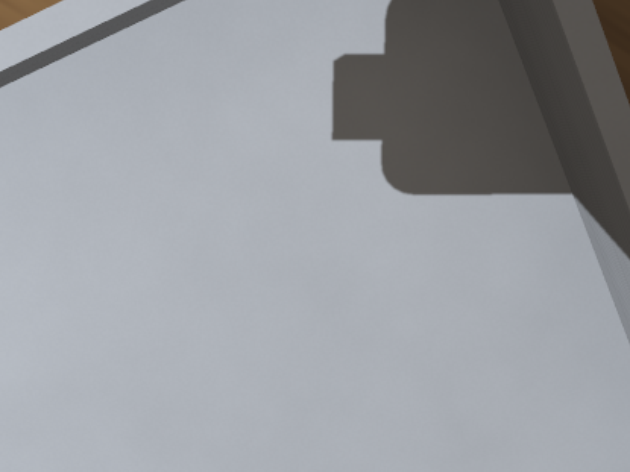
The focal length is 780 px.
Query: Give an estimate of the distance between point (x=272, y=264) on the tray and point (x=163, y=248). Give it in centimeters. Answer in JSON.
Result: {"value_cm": 2.9}
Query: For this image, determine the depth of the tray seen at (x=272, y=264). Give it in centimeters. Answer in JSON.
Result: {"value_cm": 20.5}
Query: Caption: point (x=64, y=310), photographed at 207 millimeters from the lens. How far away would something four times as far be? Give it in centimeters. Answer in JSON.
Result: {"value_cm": 82.8}
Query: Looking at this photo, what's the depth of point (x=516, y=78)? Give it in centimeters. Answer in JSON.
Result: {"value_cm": 19.2}
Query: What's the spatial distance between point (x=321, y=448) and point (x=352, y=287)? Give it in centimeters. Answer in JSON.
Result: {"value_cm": 4.8}
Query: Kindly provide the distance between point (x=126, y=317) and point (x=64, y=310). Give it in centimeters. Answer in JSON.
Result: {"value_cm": 1.7}
